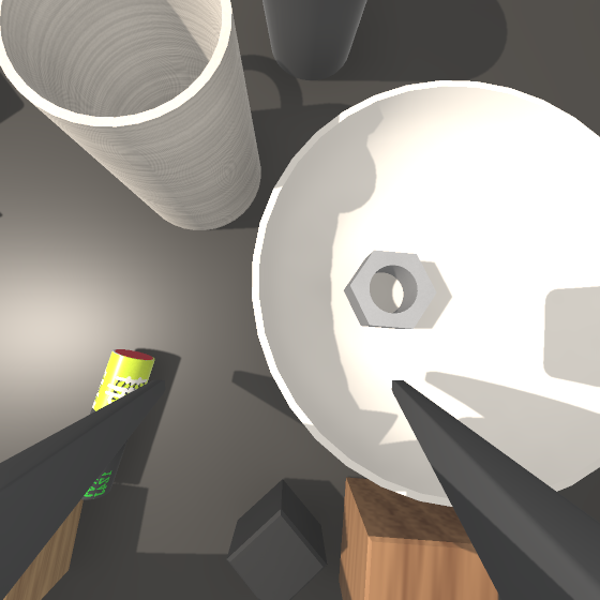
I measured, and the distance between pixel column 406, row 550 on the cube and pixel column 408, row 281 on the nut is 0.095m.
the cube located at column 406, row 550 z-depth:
0.099m
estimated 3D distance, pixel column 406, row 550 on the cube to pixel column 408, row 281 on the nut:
0.095m
